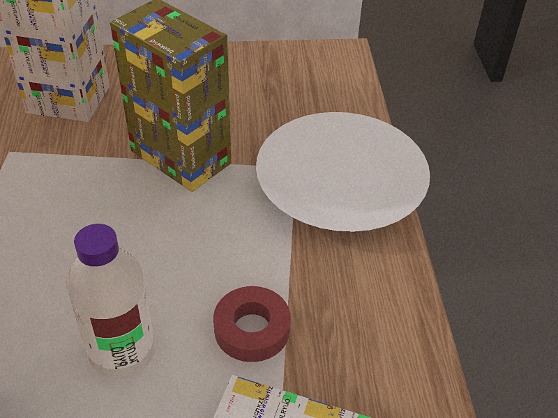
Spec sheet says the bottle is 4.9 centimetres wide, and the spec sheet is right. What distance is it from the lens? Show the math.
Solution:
True span = 4.9 cm (your figure)
Edge pixels: (74, 311), (145, 290)
Span in the image = sqrt((145 - 74)^2 + (311 - 290)^2) = 74 px
Focal length ≈ 730 px
Depth = focal length * true span / span in the image = 730 * 4.9 / 74 = 48.3 cm
